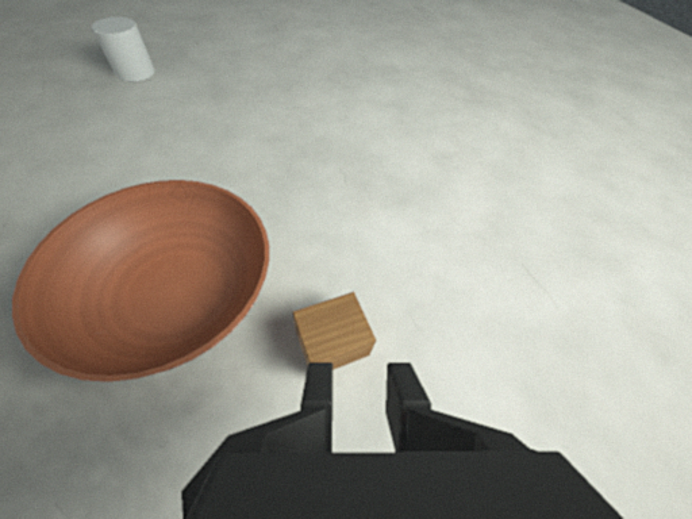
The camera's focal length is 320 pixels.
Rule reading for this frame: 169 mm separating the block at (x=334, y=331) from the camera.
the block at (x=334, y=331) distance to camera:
169 mm.
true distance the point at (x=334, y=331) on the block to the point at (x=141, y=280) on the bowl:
134 mm.
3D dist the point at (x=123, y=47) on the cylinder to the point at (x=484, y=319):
409 mm.
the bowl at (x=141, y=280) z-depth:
205 mm.
